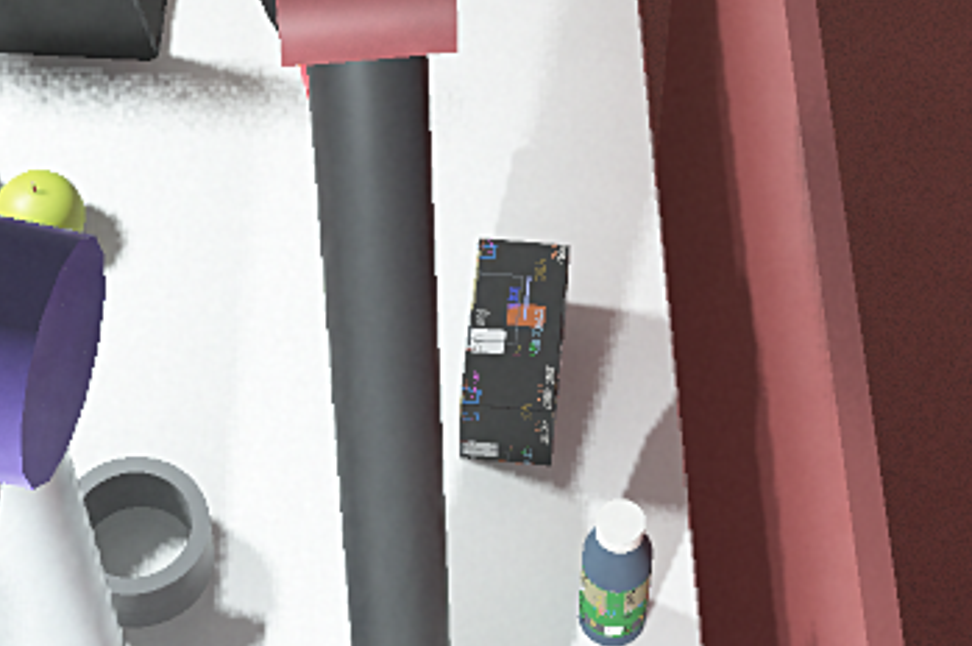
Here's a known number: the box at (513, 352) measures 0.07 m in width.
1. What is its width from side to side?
0.07 m
